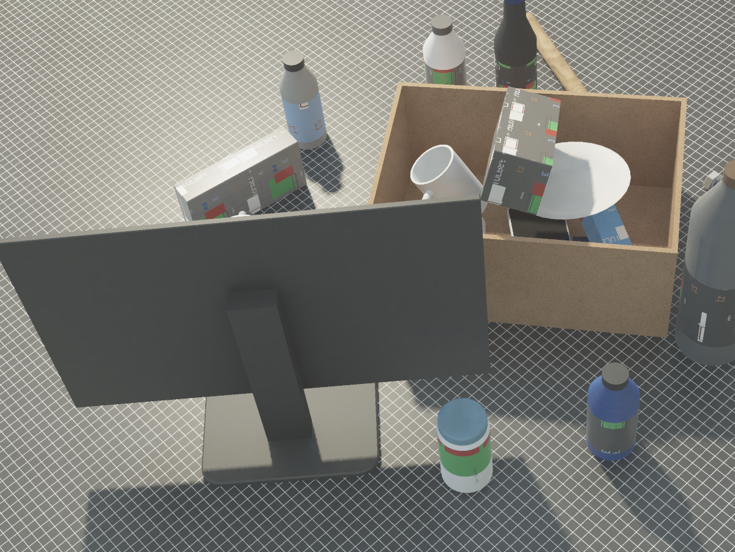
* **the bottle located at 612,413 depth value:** 4.9 ft.
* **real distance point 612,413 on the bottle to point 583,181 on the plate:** 1.1 ft.
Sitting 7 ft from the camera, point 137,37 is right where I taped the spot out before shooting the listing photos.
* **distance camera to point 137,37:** 7 ft.
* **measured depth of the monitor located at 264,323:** 4.7 ft.
